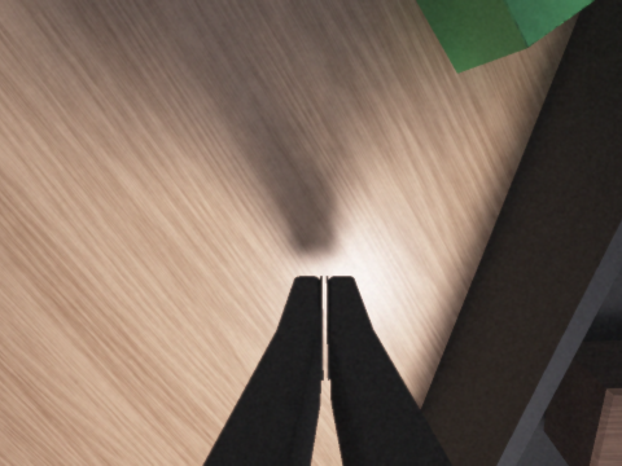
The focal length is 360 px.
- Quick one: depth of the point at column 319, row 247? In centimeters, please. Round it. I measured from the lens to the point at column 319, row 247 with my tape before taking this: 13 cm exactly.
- 13 cm.
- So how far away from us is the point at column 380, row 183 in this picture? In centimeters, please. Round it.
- About 12 cm.
